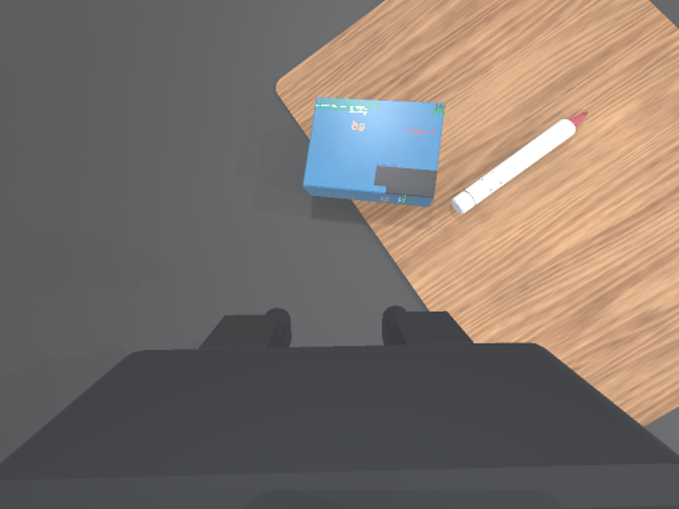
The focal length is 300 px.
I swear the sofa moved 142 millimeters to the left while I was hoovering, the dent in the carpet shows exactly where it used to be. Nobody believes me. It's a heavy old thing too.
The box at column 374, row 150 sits 207 millimeters from the camera.
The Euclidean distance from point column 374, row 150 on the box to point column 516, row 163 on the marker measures 96 millimeters.
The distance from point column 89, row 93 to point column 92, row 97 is 5 millimeters.
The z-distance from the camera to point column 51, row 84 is 290 millimeters.
